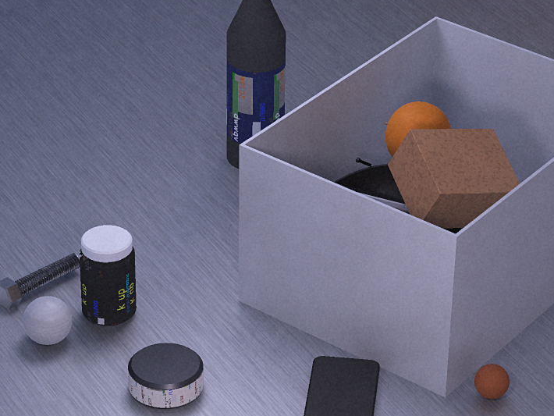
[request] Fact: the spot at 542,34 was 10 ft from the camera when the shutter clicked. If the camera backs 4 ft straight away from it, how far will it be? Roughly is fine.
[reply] 14 ft
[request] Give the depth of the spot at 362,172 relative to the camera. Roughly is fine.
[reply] 8 ft
